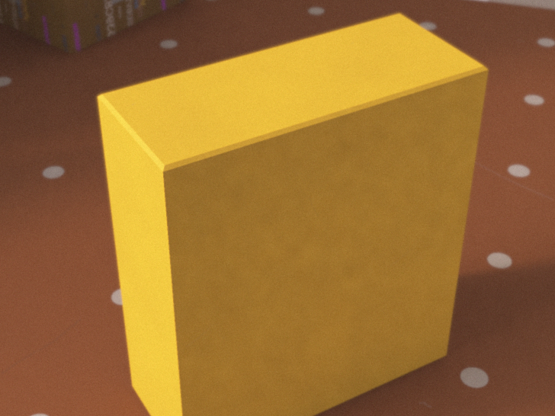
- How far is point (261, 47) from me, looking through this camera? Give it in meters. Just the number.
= 0.428
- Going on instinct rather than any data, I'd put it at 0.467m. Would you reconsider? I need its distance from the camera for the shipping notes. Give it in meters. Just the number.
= 0.428
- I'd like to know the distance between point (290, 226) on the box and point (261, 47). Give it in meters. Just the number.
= 0.227
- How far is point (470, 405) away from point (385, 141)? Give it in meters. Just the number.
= 0.086
